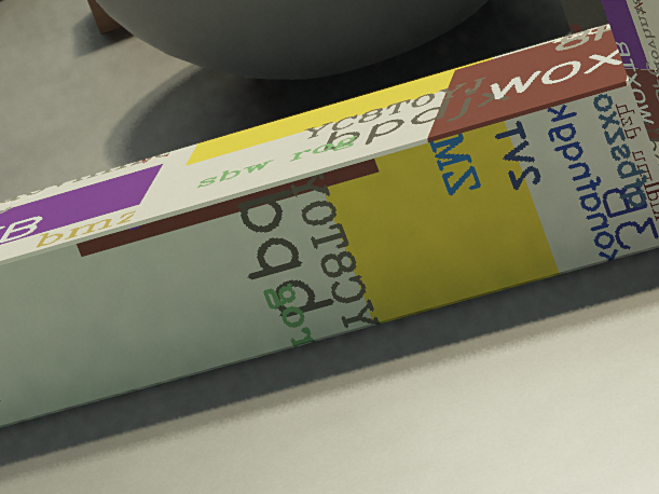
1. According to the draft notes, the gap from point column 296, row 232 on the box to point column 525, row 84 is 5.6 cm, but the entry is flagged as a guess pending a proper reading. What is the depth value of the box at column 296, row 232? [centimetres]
80.1 cm
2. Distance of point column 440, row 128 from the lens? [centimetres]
79.1 cm
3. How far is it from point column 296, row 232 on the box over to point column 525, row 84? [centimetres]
6 cm
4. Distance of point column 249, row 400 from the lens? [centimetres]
79.1 cm
